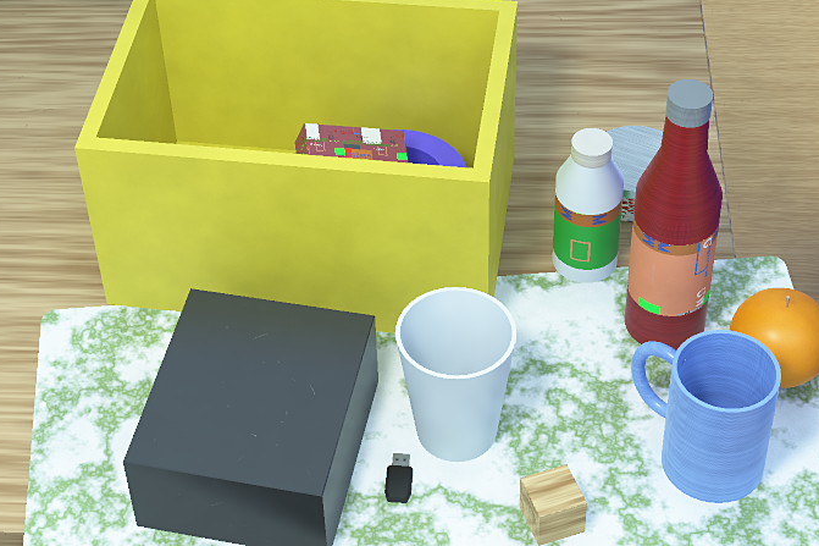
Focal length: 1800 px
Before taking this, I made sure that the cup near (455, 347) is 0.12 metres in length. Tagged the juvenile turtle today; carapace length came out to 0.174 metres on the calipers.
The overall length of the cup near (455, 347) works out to 0.12 metres.
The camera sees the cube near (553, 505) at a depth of 1.19 metres.
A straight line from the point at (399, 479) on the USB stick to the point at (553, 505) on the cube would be 0.113 metres long.
